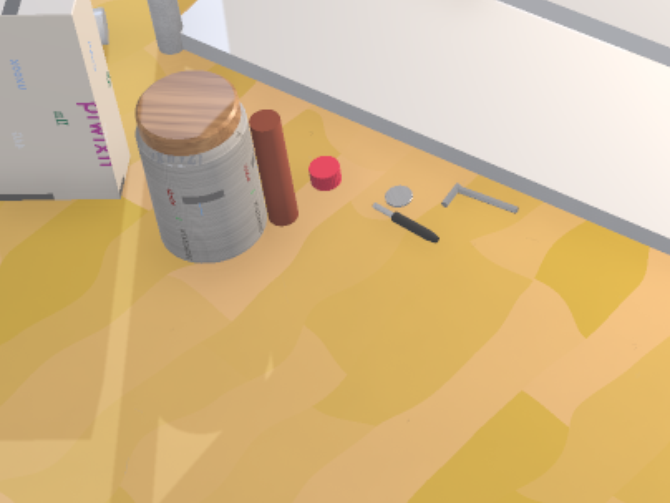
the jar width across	7 centimetres
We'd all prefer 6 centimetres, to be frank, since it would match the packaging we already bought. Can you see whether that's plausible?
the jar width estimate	7 centimetres
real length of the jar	13 centimetres
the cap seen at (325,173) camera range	161 centimetres
